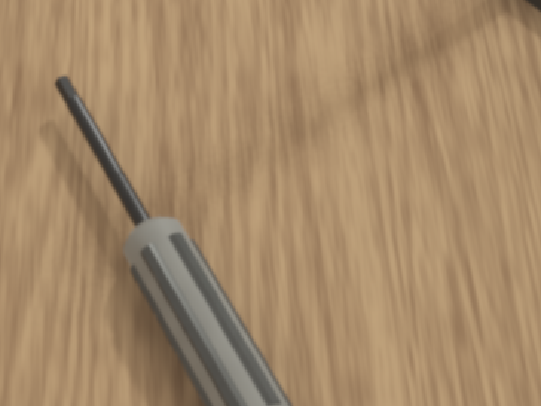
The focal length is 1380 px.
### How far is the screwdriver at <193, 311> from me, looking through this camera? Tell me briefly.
About 40cm from the camera.

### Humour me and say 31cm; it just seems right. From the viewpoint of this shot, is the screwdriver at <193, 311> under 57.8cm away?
yep

